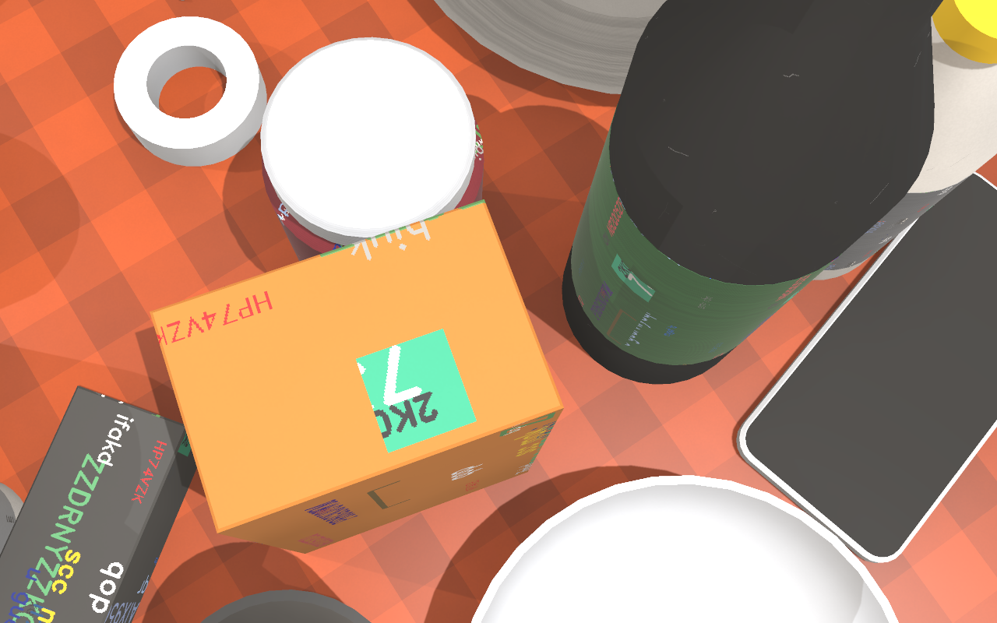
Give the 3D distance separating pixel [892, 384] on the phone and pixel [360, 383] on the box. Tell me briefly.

They're about 24.9 cm apart.

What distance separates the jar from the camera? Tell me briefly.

Maybe 32.9 cm.

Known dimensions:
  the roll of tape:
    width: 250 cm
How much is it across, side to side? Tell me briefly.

It looks closer to 5.8 cm, so I'd double-check that 250 cm.

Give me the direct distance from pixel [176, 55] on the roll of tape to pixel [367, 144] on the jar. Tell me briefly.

17.2 cm

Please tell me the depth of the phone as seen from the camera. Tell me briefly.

Roughly 44.2 cm from the viewpoint.

